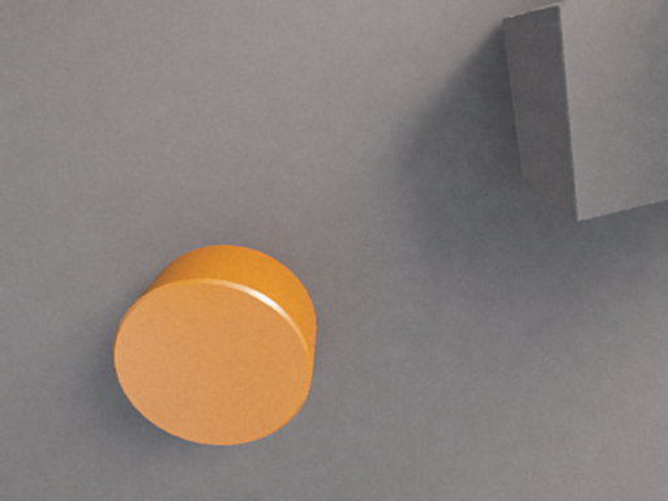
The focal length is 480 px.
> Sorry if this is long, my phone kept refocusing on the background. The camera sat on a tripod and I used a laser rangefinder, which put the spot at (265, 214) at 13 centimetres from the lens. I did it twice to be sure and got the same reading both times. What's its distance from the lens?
No need to estimate: it's 13 centimetres.
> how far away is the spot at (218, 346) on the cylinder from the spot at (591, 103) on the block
Straight line: 9.7 centimetres.
